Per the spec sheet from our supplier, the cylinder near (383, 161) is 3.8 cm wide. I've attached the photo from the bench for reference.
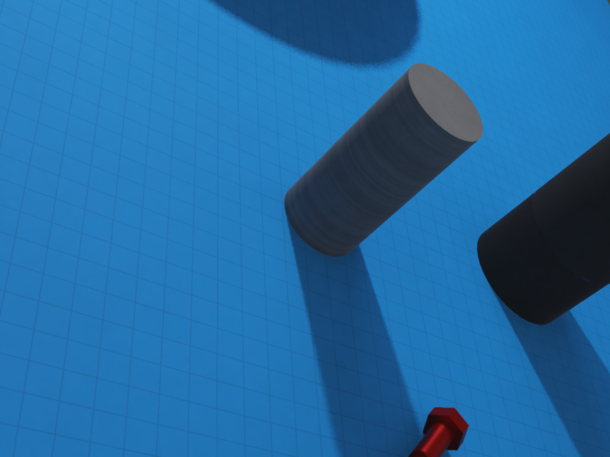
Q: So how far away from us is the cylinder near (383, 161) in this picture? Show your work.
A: Physical size ≈ 3.8 cm (your figure)
Opposite edges: (348, 130), (414, 196)
Size in pixels = √((414 − 348)² + (196 − 130)²) = 93 px
Focal length ≈ 870 px
Depth = focal length × physical size ÷ size in pixels = 870 × 3.8 ÷ 93 = 35.5 cm
